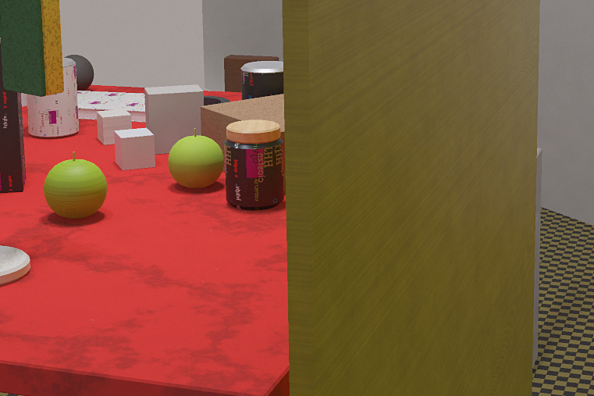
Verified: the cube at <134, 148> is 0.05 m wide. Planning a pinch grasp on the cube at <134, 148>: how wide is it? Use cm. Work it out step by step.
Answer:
Actual size = 5.0 cm, as given
So the width is 5.0 cm.
